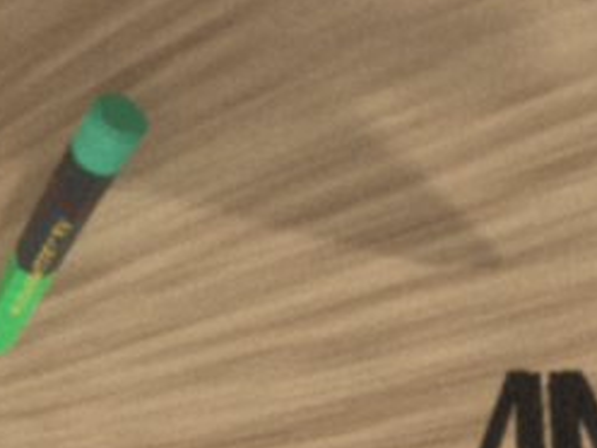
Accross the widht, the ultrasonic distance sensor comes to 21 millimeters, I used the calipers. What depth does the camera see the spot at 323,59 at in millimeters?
106
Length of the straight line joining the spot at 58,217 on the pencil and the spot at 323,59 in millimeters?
53
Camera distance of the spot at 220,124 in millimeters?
117
